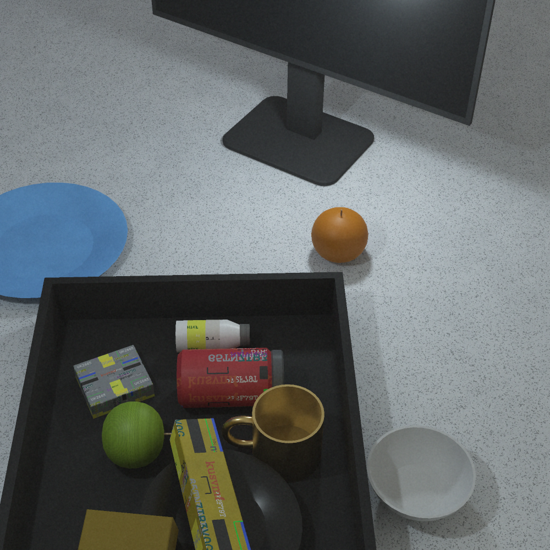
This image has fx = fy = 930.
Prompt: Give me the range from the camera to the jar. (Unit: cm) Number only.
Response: 113.7

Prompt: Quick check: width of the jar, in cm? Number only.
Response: 7.1

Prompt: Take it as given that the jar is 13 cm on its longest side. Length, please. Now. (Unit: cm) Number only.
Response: 13

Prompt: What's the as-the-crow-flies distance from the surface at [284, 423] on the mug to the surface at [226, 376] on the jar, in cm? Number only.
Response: 9.5

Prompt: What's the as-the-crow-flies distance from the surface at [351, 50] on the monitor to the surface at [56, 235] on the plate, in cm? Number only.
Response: 52.4

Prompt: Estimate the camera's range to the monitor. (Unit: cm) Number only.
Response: 139.6

